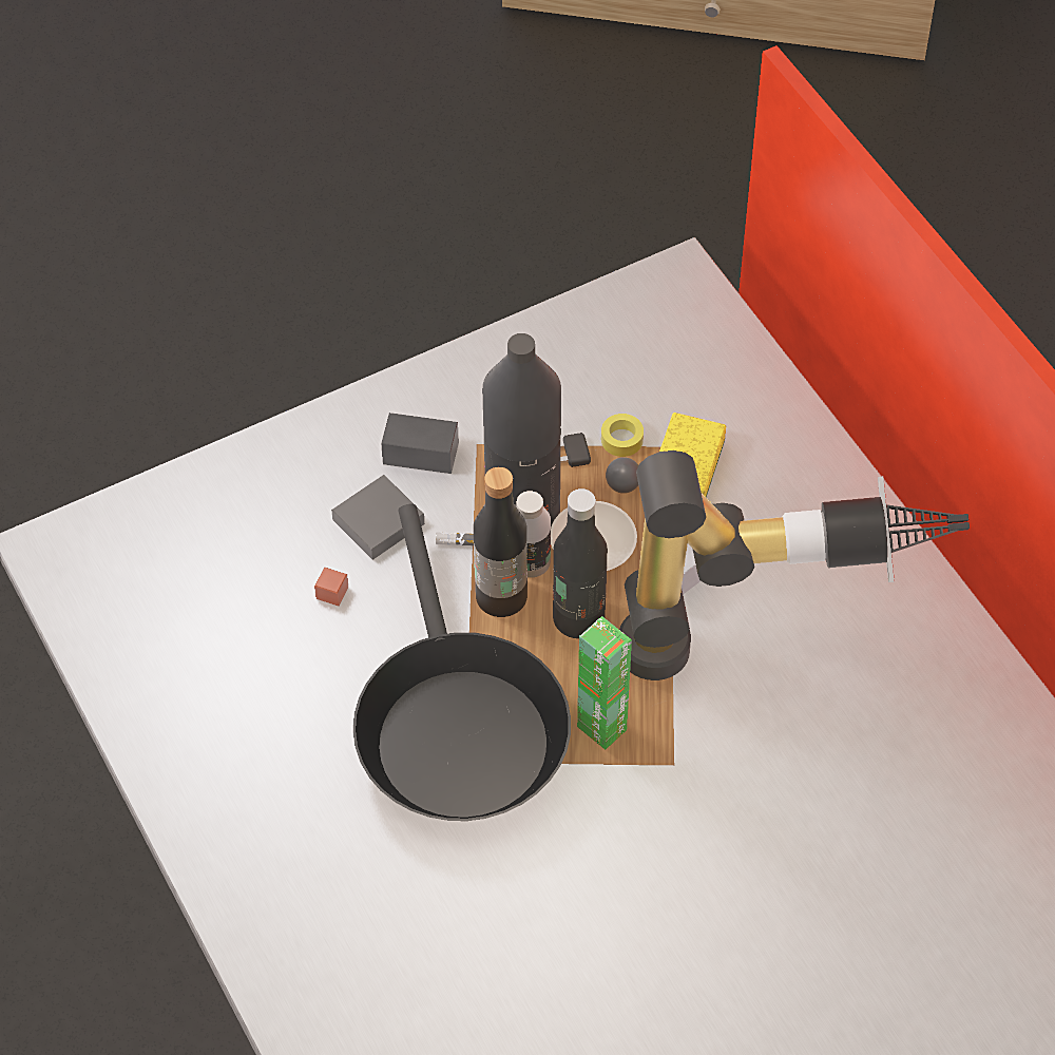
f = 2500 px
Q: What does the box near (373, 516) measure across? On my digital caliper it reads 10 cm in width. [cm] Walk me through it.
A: Actual size = 10.0 cm (given)
There's nothing to calculate: the width is 10.0 cm.
